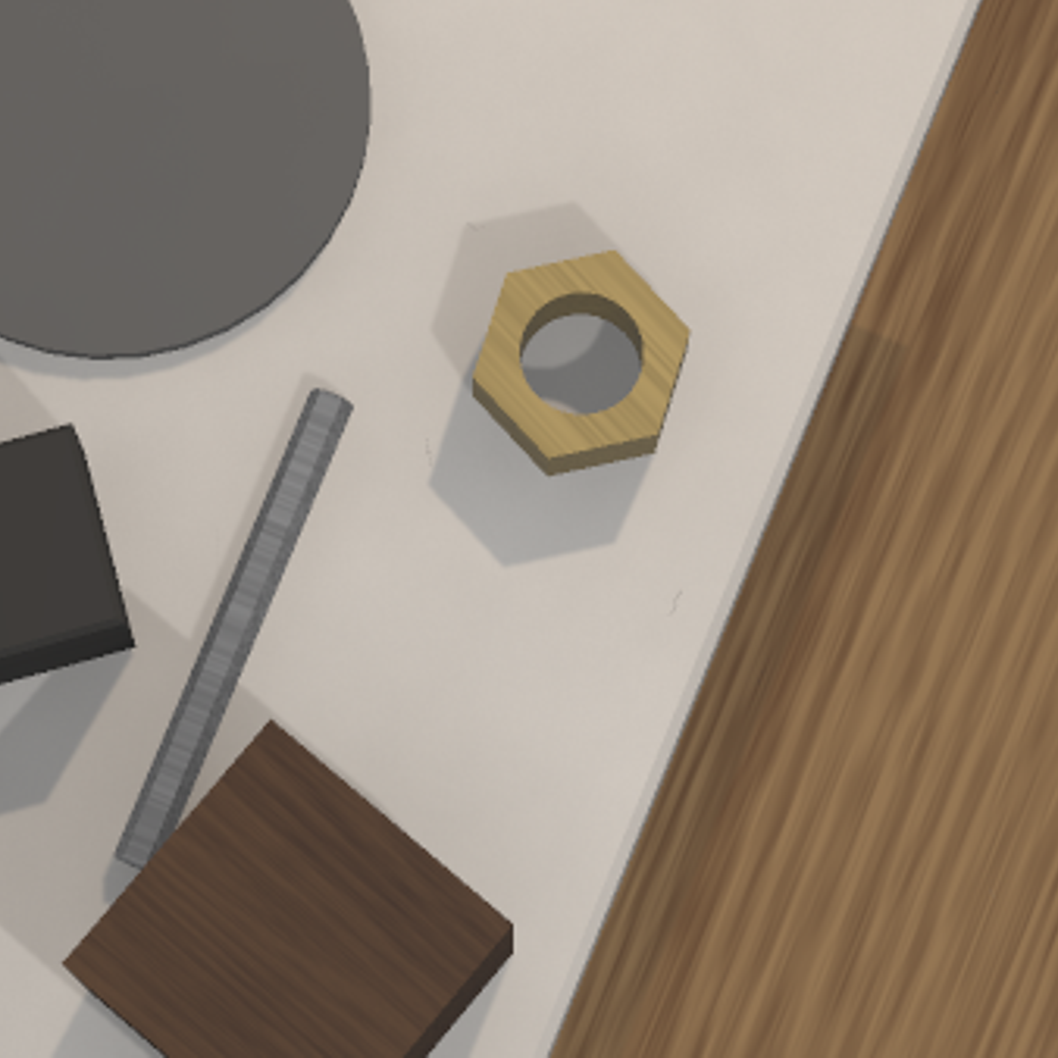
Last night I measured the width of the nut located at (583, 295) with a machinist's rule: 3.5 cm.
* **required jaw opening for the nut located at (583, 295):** 3.5 cm.
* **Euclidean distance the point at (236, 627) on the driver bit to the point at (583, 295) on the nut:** 8.8 cm.
